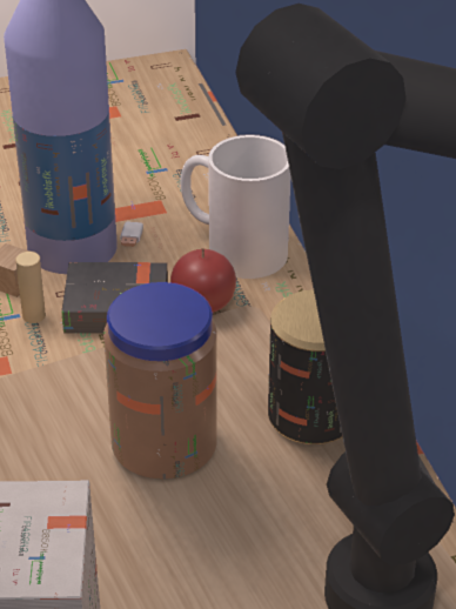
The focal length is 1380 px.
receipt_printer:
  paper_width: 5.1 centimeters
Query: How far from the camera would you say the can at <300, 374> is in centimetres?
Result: The depth at the can at <300, 374> is 108.5 centimeters.
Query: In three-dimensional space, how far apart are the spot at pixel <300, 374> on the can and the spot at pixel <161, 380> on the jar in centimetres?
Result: The 3D distance between the spot at pixel <300, 374> on the can and the spot at pixel <161, 380> on the jar comes to 12 centimeters.
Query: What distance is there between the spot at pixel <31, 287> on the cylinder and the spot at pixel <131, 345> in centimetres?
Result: Taking depth into account, the spot at pixel <31, 287> on the cylinder and the spot at pixel <131, 345> are 23.7 centimeters apart.
